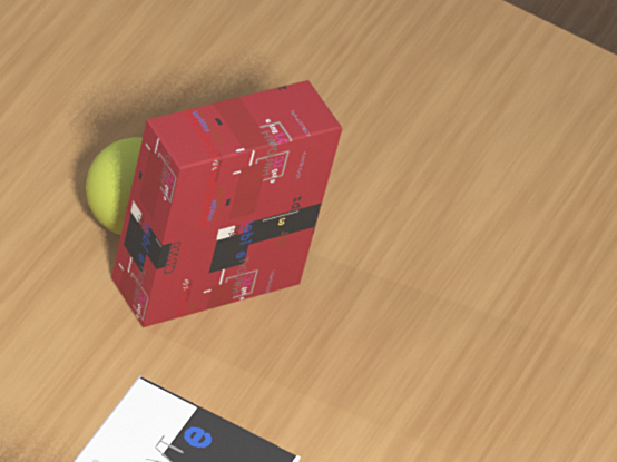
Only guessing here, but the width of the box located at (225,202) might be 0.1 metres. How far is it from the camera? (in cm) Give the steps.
Actual span ≈ 8.2 cm
Endpoints: (123, 229), (328, 177)
Apparent span = √((328 - 123)² + (229 - 177)²) = 211 px
Focal length ≈ 3710 px
Distance from the camera = focal length · actual span / apparent span = 3710 · 8.2 / 211 = 144.2 cm
